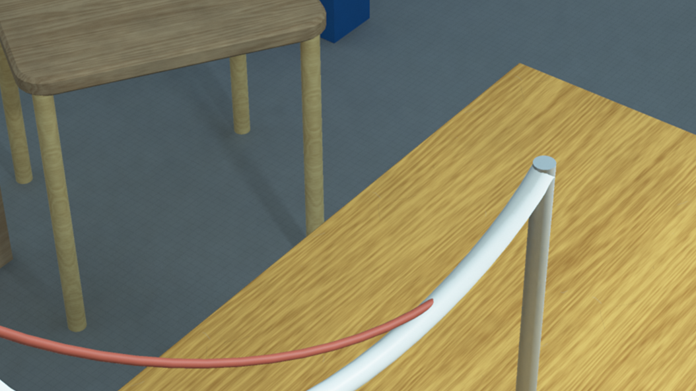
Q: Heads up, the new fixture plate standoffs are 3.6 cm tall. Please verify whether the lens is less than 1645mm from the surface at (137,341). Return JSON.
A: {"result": false}
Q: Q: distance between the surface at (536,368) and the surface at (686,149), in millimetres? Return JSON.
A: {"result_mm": 463}
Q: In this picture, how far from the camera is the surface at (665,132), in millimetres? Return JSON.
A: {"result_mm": 1429}
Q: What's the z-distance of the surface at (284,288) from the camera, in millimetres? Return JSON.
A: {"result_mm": 1280}
